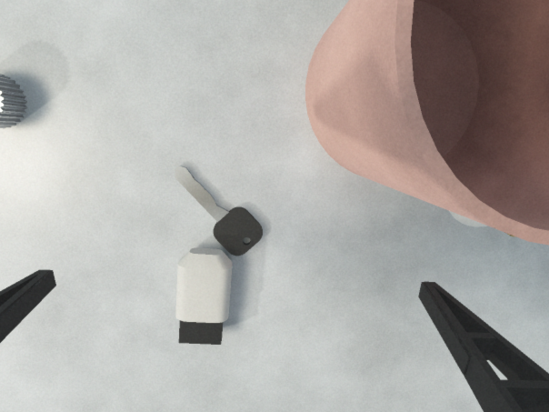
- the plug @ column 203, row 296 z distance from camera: 7 inches
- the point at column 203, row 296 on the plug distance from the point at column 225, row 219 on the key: 1.5 inches
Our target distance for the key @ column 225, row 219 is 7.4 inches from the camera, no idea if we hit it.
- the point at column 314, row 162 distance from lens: 7.2 inches
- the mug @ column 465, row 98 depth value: 7 inches
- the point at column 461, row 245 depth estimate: 7.8 inches
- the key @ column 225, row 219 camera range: 7.2 inches
